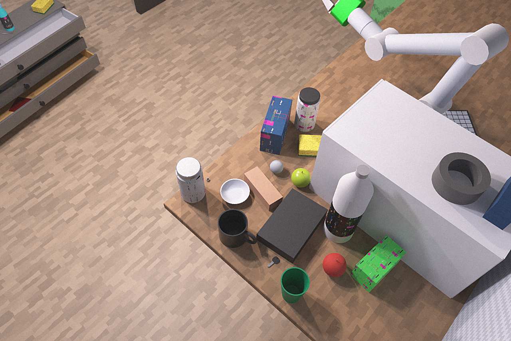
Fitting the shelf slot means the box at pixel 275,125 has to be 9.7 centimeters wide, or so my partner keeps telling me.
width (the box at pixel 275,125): 7.4 centimeters
